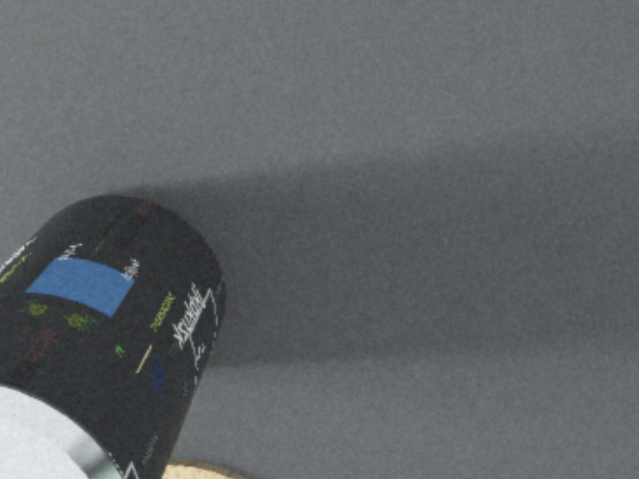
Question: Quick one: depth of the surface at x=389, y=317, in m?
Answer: ~0.297 metres

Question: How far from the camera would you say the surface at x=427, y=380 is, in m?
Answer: ~0.305 metres

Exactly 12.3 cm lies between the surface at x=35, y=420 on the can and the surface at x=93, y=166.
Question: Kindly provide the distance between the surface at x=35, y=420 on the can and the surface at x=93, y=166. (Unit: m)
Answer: 0.123 metres

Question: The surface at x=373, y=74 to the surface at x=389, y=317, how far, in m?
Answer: ~0.08 metres

